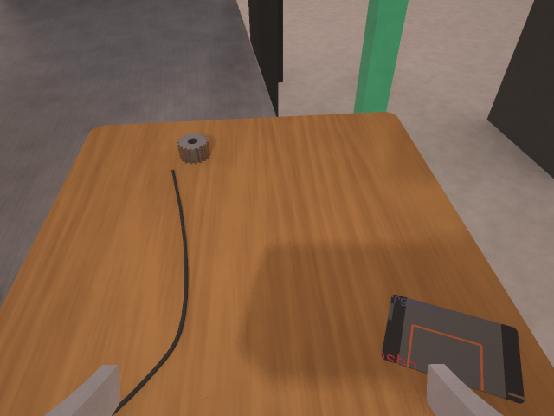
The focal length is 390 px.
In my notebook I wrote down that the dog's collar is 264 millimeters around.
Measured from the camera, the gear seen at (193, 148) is 408 millimeters away.
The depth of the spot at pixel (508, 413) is 232 millimeters.
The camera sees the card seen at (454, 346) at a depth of 263 millimeters.
